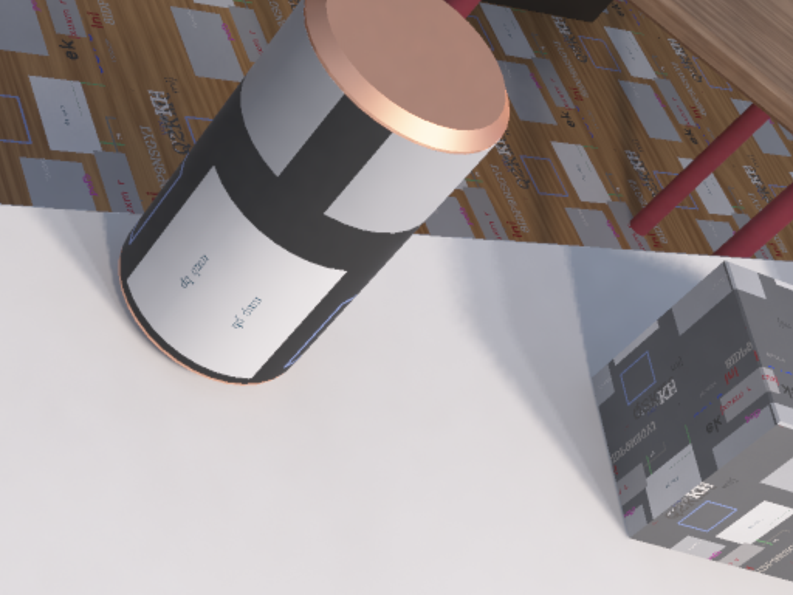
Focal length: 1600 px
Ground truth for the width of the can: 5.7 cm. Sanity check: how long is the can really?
11.9 cm
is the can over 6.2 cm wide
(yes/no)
No
